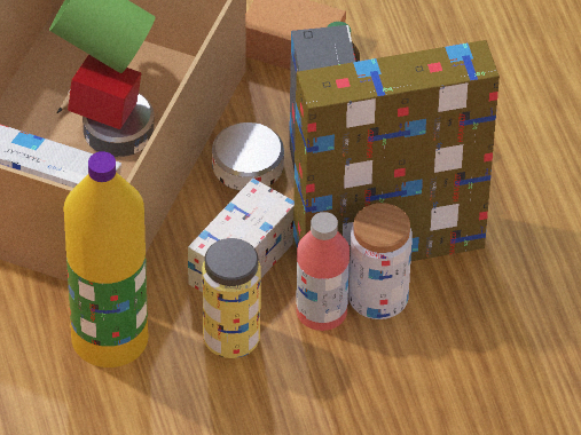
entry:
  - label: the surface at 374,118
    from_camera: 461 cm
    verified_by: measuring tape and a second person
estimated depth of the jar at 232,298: 465 cm
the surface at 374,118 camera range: 461 cm
